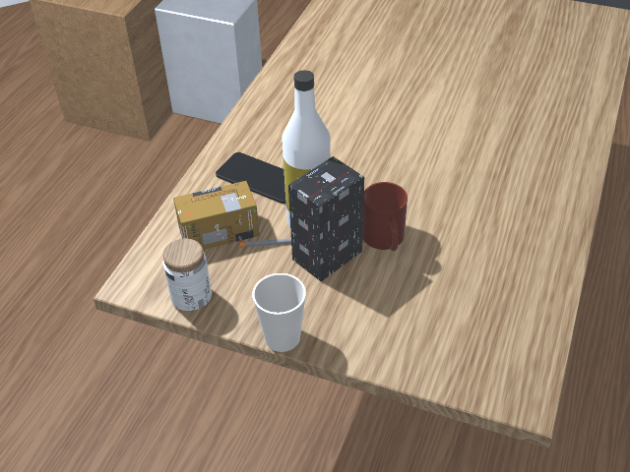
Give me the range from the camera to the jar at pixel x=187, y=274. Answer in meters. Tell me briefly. The depth is 1.24 m.
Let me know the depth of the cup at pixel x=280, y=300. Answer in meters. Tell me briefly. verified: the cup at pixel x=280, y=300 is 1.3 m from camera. It's 1.3 m, as stated.
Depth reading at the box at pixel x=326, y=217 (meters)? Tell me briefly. The depth is 1.3 m.
